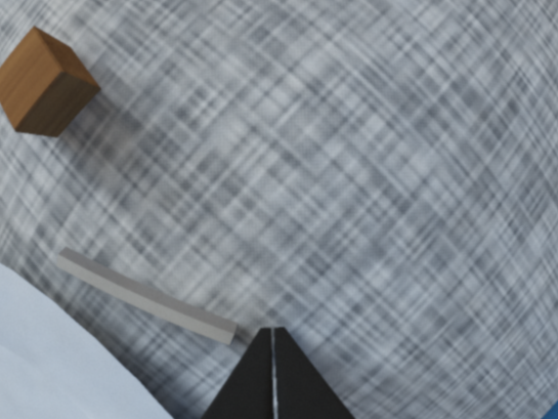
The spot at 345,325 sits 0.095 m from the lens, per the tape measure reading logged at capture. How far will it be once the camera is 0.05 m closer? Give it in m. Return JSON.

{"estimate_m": 0.045}

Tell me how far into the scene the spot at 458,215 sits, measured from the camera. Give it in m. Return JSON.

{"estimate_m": 0.092}

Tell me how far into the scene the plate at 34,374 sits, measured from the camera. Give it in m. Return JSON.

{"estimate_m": 0.093}

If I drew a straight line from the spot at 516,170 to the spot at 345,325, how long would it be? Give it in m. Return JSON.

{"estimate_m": 0.077}

